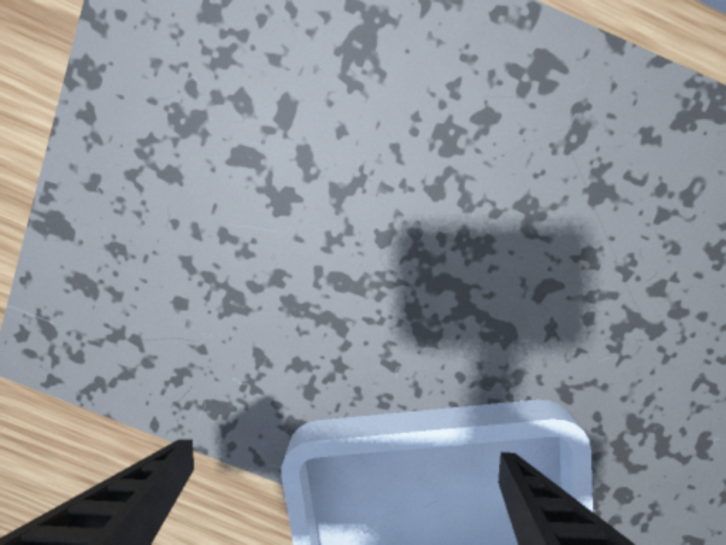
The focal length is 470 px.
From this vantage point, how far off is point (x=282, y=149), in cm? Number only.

19

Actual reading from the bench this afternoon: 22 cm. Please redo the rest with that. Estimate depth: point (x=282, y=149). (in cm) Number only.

22

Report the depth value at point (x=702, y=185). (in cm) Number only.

21.6

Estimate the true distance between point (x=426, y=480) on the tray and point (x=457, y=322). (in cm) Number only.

8.8

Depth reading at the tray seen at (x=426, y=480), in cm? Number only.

24.9

